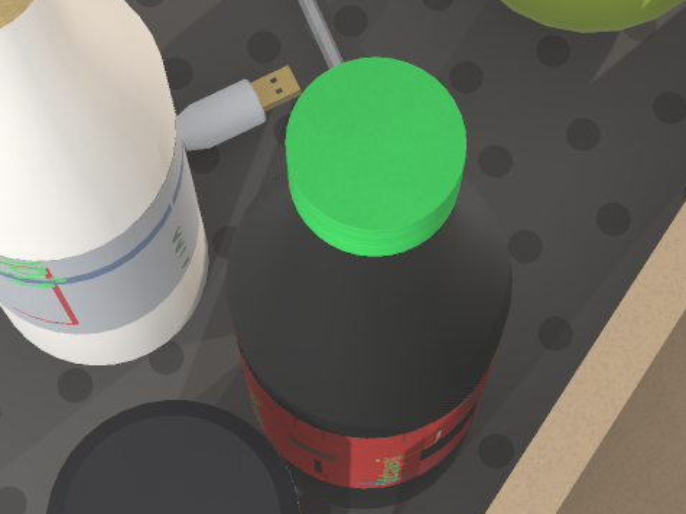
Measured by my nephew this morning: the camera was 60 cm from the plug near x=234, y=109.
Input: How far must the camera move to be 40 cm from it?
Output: That would be 20 cm.
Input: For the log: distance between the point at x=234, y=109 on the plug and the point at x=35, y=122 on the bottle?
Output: Measured in 3D, the distance from the point at x=234, y=109 on the plug to the point at x=35, y=122 on the bottle is 17.9 cm.
